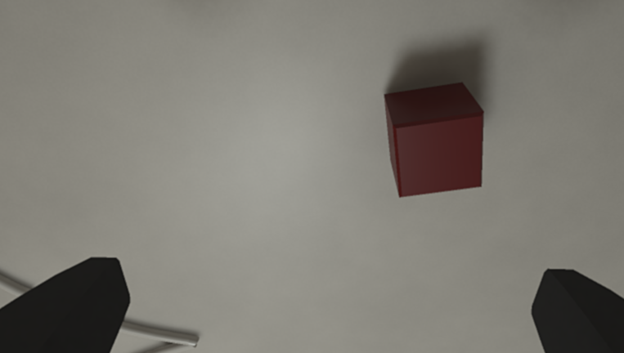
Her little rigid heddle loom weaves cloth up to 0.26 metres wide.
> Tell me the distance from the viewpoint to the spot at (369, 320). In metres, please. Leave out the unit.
0.233
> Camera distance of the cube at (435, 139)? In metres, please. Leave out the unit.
0.144
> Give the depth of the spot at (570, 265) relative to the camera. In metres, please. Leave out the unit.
0.208
